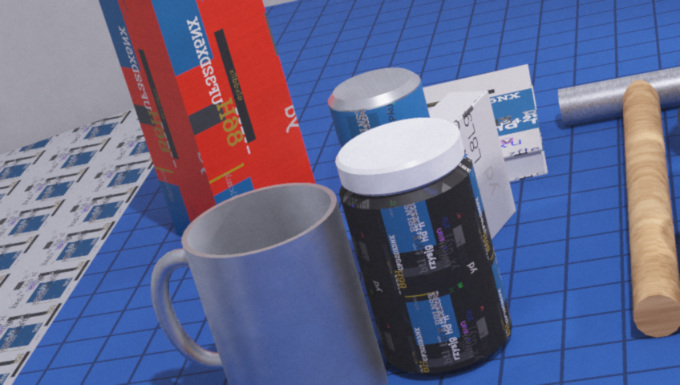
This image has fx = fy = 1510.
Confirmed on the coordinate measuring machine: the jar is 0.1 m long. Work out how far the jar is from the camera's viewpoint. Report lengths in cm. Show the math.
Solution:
Actual span ≈ 10.0 cm (from the question)
Endpoints: (392, 123), (454, 373)
Span in the image = √((454 − 392)² + (373 − 123)²) = 258 px
Depth = focal length × actual span ÷ span in the image = 1510 × 10.0 ÷ 258 = 58.5 cm
